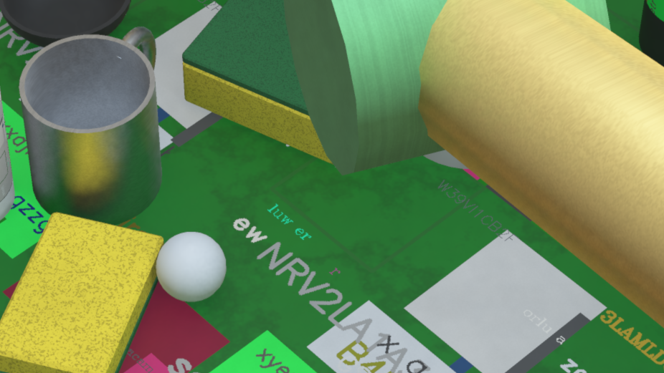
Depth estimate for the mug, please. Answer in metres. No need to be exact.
About 1.4 metres.
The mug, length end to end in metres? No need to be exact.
About 0.1 metres.
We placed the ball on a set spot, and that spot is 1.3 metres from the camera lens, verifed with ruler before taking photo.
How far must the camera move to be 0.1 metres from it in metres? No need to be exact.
1.2 metres.
